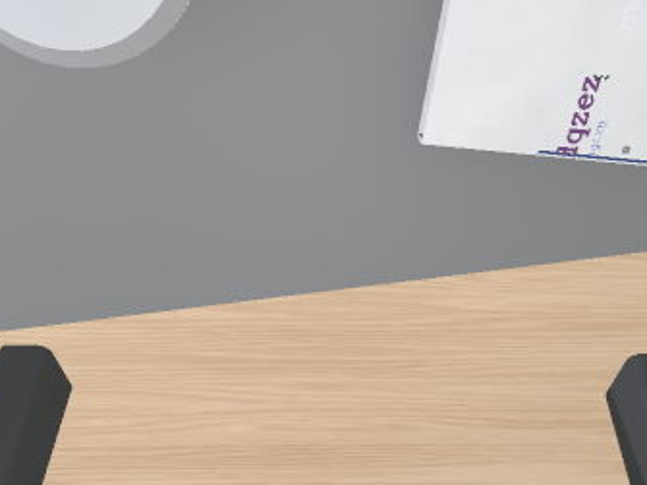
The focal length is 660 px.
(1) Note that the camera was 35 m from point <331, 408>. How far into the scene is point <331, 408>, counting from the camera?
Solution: It looks closer to 35 centimeters, so I'd double-check that 35 m.
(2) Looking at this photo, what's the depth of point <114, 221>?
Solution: 29 centimeters
